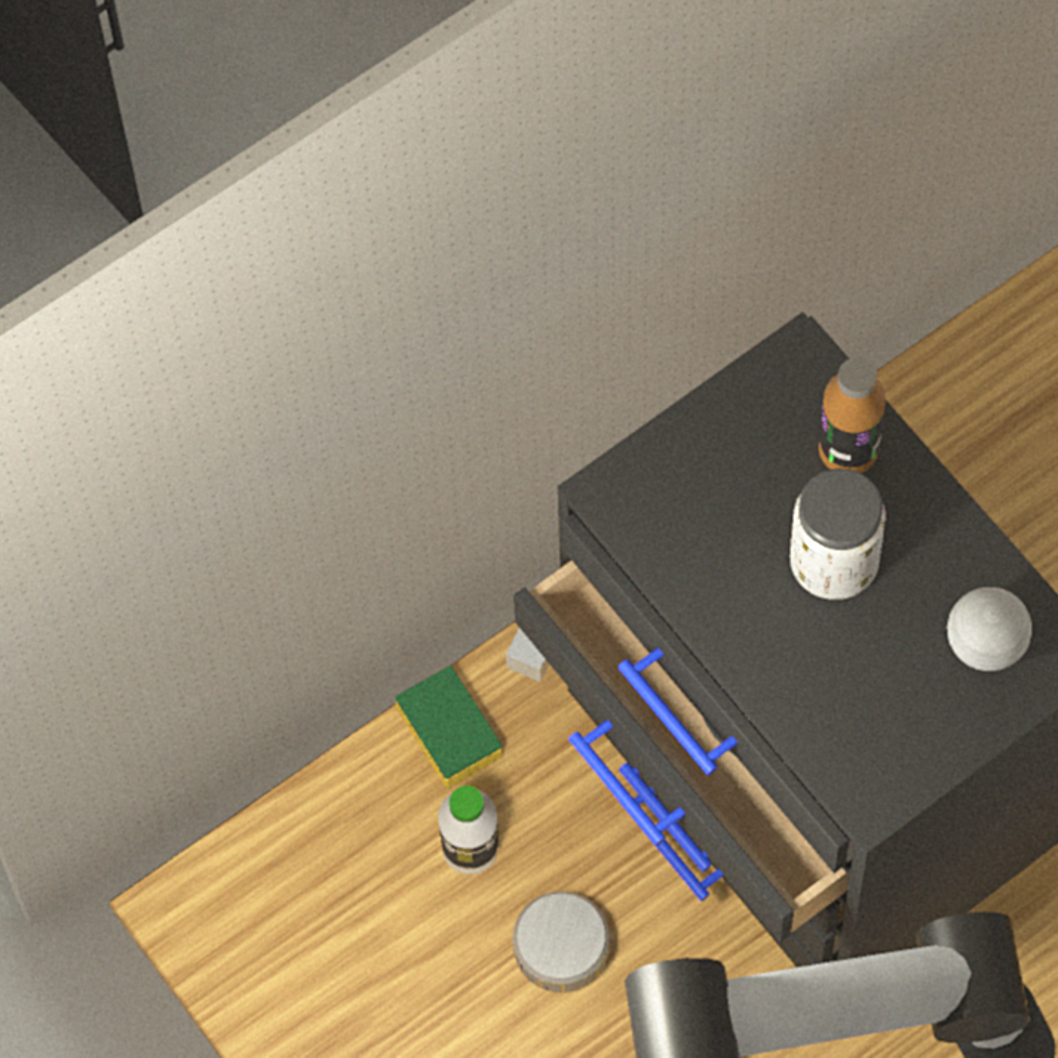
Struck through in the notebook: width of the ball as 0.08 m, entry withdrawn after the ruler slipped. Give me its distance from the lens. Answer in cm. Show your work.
Actual size ≈ 6.5 cm
Edges: (948, 629), (1030, 629)
Apparent size = 1030 - 948 = 82 px
Focal length ≈ 4360 px
Depth = focal length · actual size / apparent size = 4360 · 6.5 / 82 = 345.6 cm
